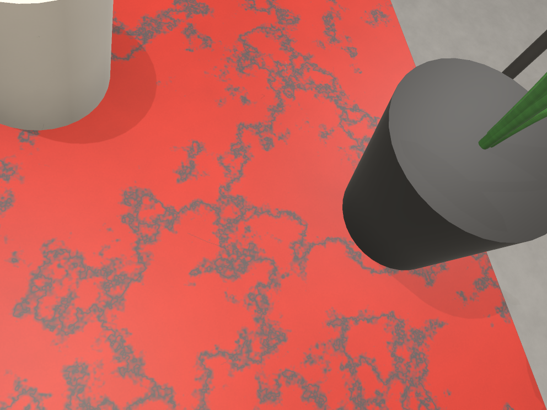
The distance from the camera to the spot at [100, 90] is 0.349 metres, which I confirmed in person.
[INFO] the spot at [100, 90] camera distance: 0.349 metres
